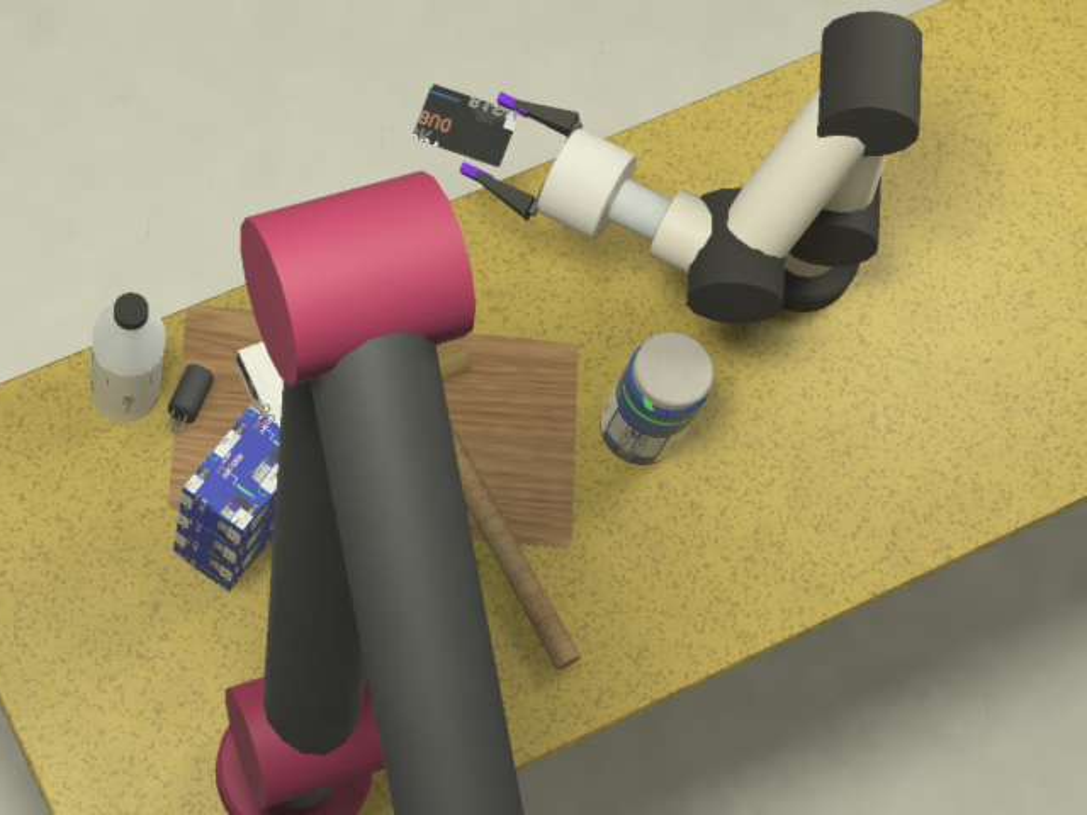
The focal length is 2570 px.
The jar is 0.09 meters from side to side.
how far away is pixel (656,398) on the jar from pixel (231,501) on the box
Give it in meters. 0.48 meters
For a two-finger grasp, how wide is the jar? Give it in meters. 0.09 meters
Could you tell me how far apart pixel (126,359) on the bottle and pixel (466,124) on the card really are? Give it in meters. 0.47 meters
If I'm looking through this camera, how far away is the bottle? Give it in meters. 2.72 meters
